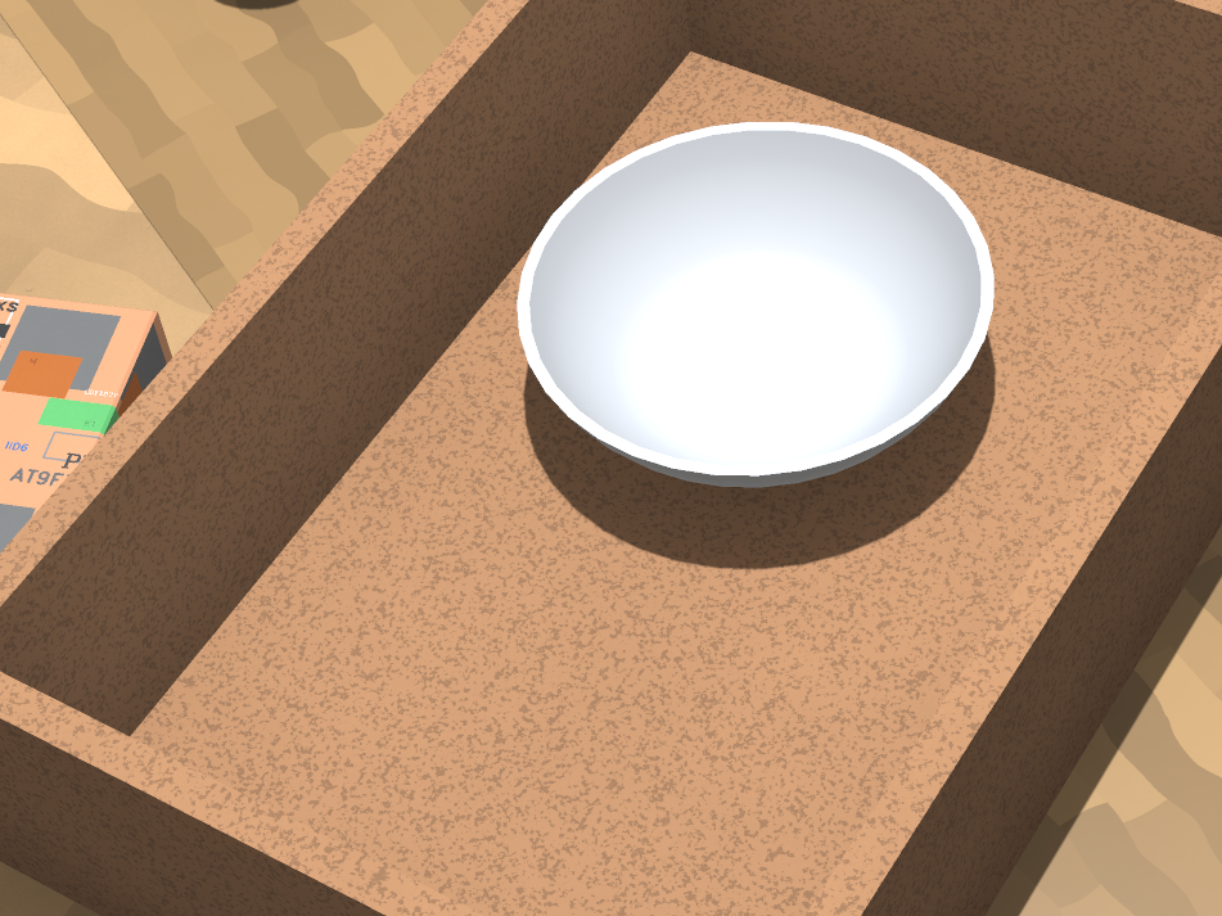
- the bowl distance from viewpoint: 0.731 meters
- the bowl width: 0.112 meters
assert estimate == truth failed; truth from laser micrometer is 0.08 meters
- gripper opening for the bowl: 0.08 meters
